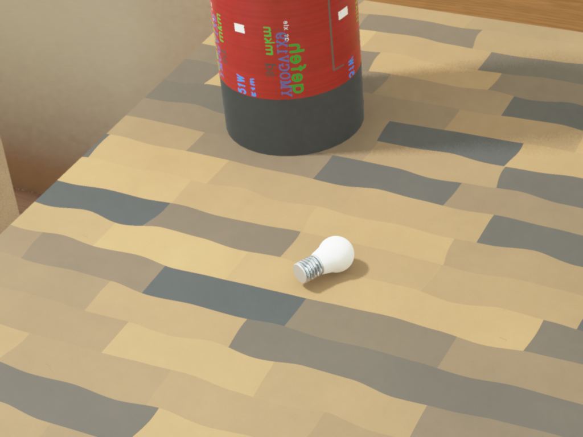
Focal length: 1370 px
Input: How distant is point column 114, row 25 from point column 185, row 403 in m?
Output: ~1.533 meters
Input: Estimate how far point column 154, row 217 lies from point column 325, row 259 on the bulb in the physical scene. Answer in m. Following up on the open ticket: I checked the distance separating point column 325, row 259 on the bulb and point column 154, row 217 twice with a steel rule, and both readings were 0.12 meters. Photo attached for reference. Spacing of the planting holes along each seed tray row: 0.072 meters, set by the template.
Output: 0.12 meters
